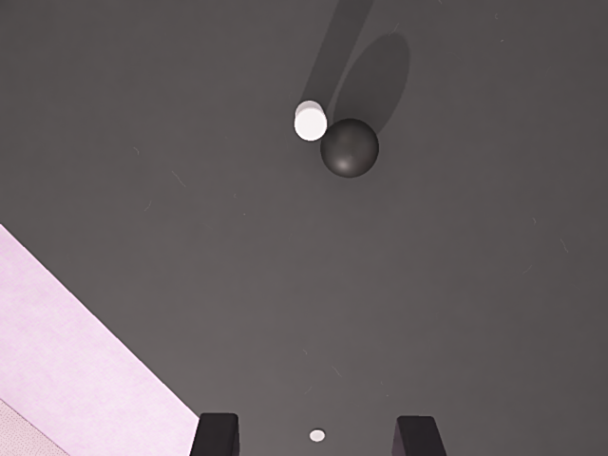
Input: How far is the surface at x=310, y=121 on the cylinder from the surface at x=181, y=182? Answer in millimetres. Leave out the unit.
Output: 165
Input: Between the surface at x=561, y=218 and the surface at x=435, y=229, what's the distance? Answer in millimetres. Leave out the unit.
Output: 139
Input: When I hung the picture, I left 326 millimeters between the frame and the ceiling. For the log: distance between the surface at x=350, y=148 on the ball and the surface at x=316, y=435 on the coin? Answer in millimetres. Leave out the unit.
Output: 407
